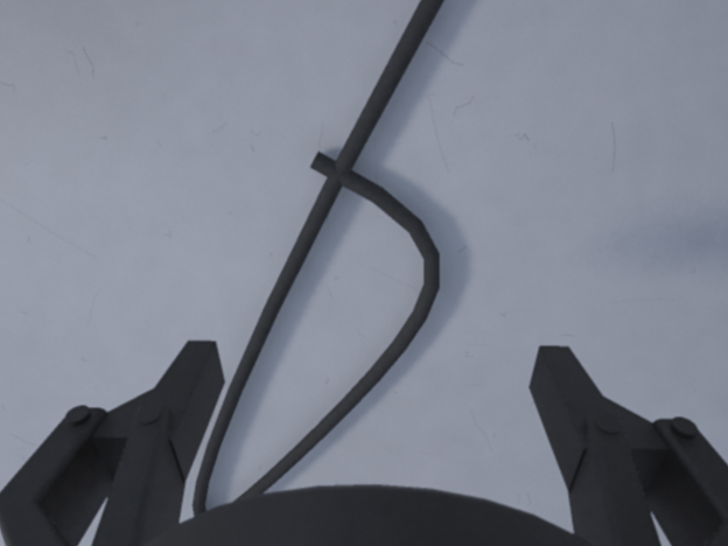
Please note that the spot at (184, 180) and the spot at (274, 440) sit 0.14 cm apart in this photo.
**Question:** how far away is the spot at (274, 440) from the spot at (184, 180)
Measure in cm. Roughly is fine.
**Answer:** It looks closer to 12 cm, so I'd double-check that 0.14 cm.

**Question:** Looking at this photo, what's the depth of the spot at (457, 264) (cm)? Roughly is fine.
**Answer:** Around 17 cm.

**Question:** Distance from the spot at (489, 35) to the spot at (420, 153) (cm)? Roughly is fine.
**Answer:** Around 4 cm.

